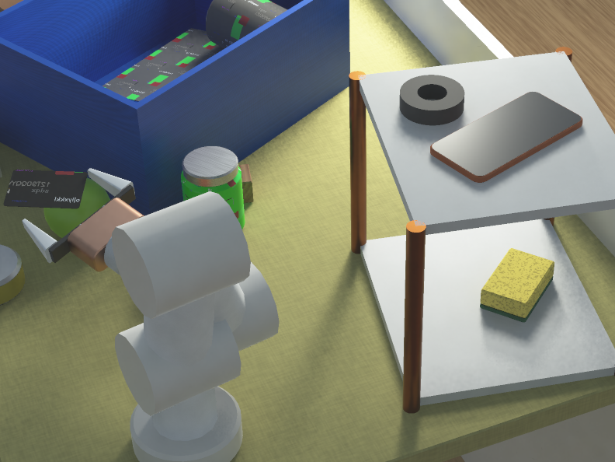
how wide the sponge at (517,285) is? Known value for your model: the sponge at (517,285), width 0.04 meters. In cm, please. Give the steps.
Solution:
True size ≈ 4.0 cm (your figure)
So the width is 4.0 cm.
